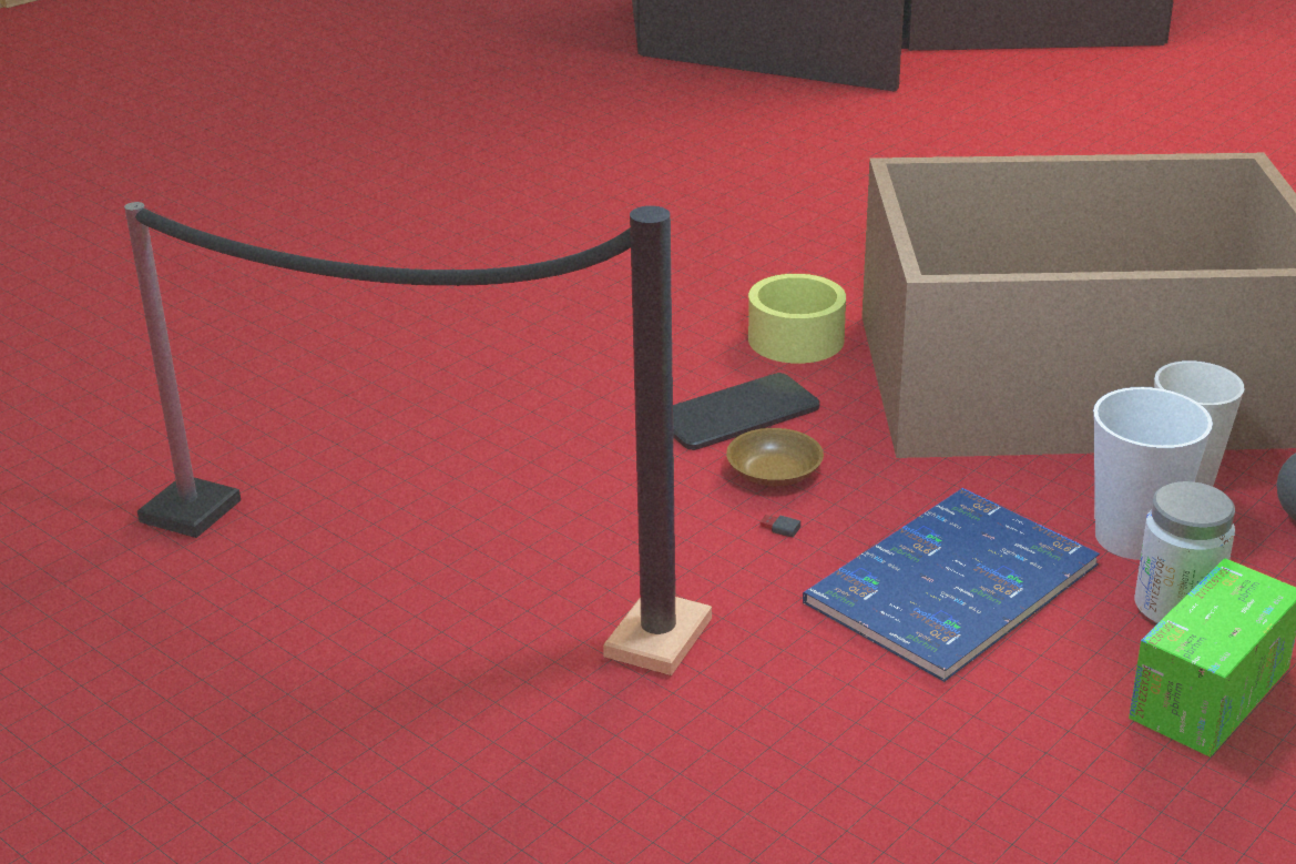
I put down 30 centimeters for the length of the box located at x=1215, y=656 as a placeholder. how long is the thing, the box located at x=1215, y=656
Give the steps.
Distance from the camera: about 126.8 cm
Endpoints: (1150, 727), (1279, 581)
Span in pixels = sqrt((1279 - 1150)^2 + (727 - 581)^2) = 195 px
Focal length: about 1790 px
Real span = distance from the camera * span in pixels / focal length = 126.8 * 195 / 1790 = 13.8 cm
